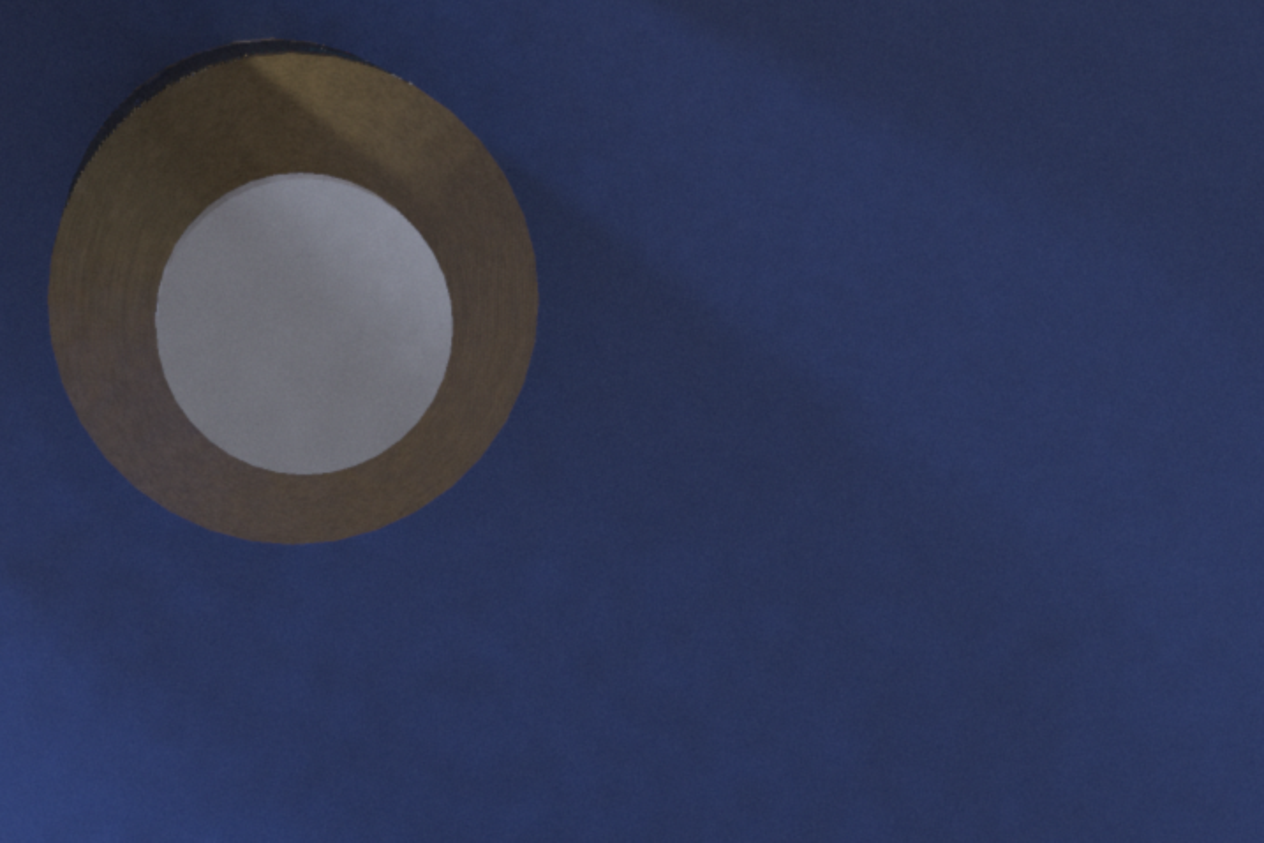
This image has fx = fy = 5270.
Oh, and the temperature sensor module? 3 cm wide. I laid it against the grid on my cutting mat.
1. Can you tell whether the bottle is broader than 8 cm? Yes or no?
No
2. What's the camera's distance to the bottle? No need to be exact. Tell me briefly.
The distance from the camera to the bottle is 53 cm.
